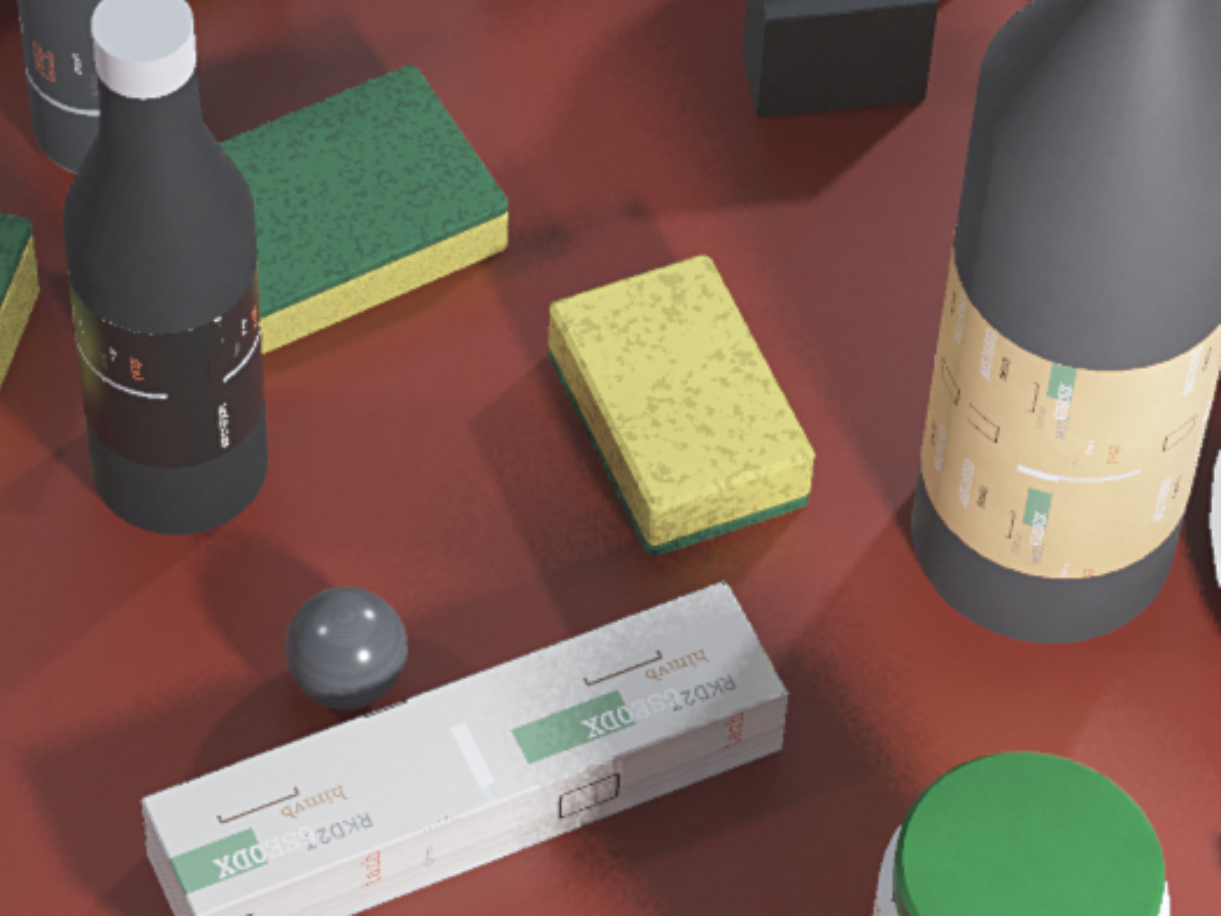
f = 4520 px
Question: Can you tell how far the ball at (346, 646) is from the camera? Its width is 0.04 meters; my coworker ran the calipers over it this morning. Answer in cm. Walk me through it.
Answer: Actual size ≈ 4.0 cm (given)
Endpoints: (293, 673), (399, 620)
Apparent size = √((399 - 293)² + (673 - 620)²) = 119 px
Distance = focal length · actual size / apparent size = 4520 · 4.0 / 119 = 151.9 cm
